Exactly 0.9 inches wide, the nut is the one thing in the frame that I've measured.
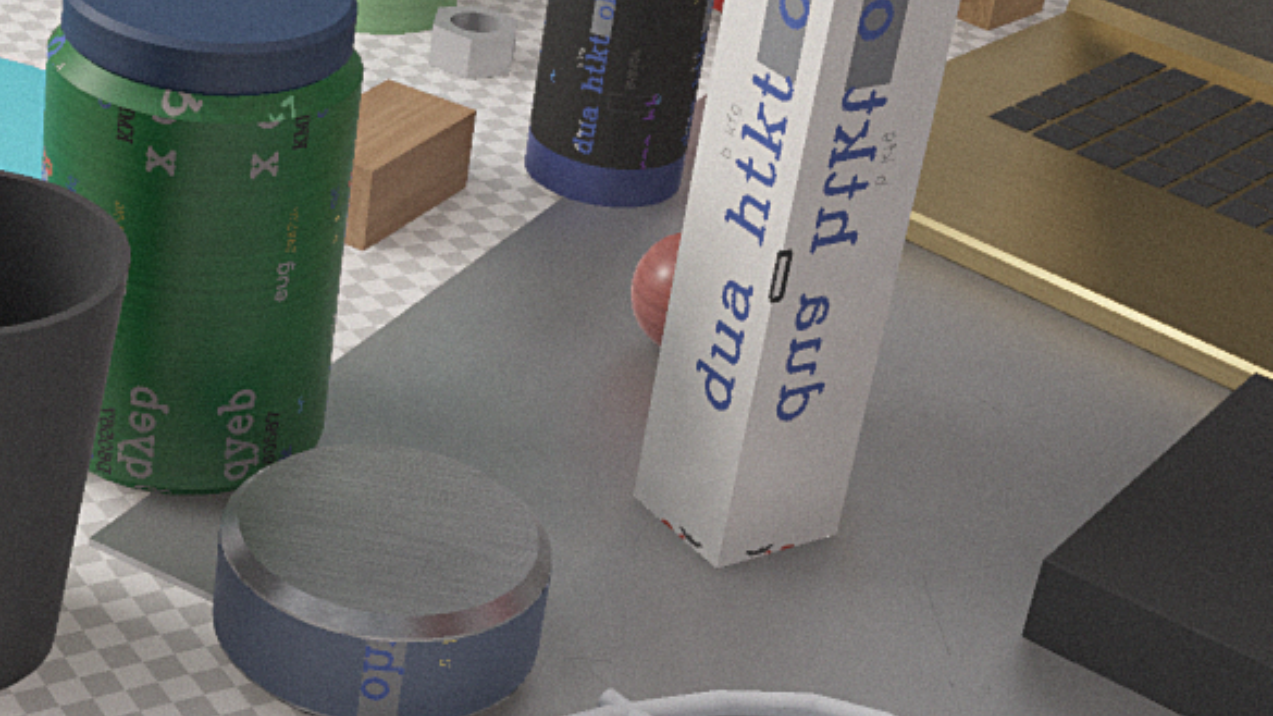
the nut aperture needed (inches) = 0.9
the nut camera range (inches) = 28.1
